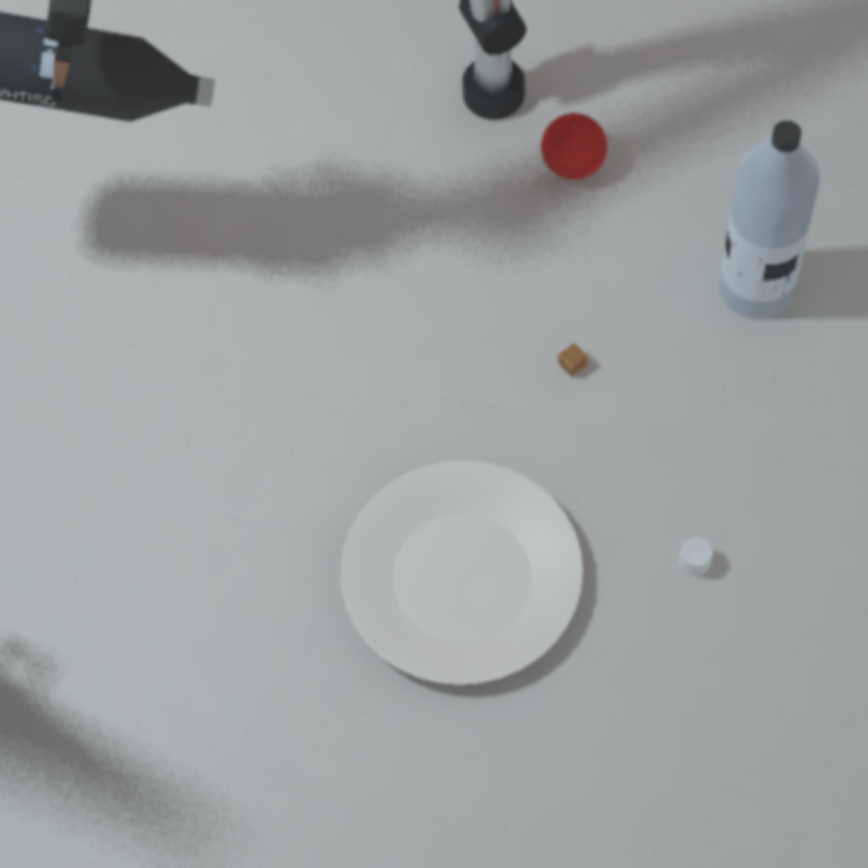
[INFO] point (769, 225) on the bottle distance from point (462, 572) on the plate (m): 0.5
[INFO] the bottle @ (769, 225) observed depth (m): 2.26
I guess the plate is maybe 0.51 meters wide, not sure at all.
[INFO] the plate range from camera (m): 2.3
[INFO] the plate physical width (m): 0.26
